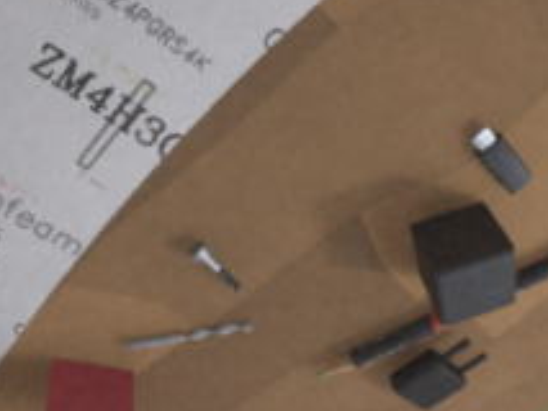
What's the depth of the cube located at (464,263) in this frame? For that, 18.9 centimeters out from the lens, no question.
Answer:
18.9 centimeters.
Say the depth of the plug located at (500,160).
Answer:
About 19.5 centimeters.
